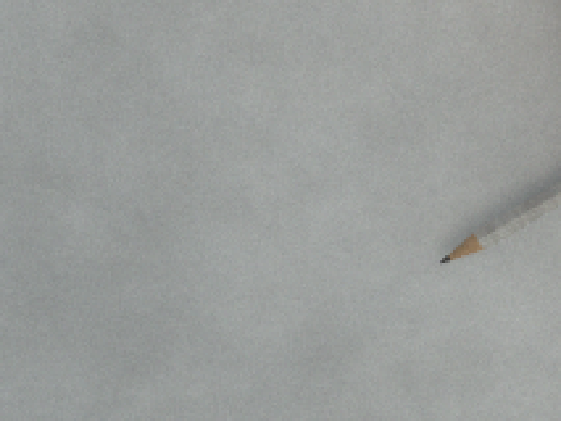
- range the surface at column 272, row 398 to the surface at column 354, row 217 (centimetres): 10.3
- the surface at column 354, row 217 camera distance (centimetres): 39.6
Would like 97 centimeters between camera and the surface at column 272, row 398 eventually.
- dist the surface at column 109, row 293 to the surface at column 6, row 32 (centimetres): 12.1
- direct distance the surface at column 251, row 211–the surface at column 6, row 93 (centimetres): 10.8
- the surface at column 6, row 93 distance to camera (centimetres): 38.9
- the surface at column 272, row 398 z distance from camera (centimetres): 44.3
